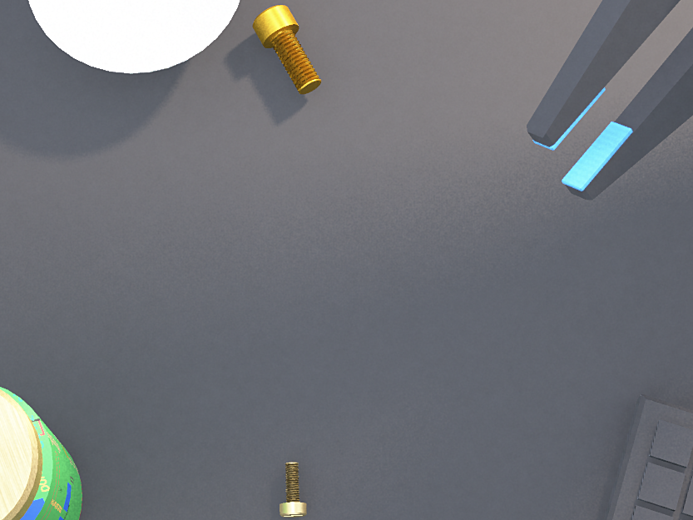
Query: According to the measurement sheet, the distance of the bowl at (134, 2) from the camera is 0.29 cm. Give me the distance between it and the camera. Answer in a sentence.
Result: It looks closer to 79.1 cm, so I'd double-check that 0.29 cm.
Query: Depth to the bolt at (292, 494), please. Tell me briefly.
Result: Roughly 72.5 cm.
